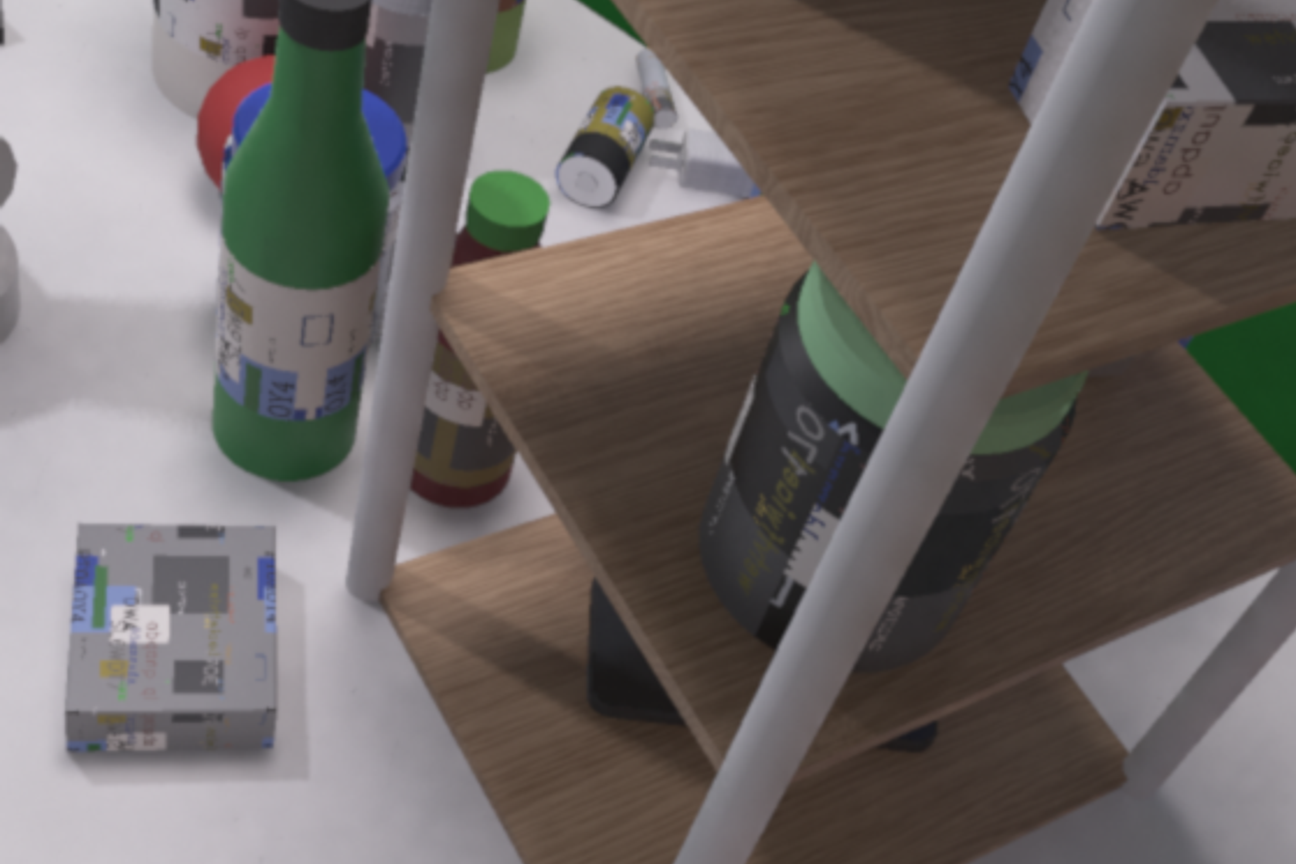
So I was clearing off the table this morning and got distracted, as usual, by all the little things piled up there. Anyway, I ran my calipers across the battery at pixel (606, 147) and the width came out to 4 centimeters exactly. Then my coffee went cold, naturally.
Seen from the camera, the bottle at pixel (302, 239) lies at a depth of 84 centimeters.
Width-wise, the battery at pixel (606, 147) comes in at 4 centimeters.
